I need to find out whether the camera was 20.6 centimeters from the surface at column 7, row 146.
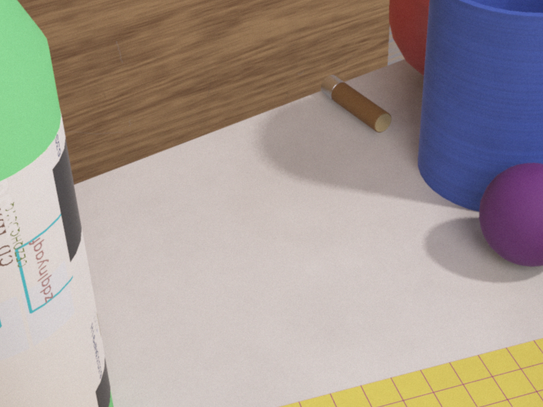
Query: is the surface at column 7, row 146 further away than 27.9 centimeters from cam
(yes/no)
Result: No.
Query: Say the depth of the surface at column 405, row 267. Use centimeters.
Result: 37.9
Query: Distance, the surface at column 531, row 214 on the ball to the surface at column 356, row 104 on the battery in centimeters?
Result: 13.3
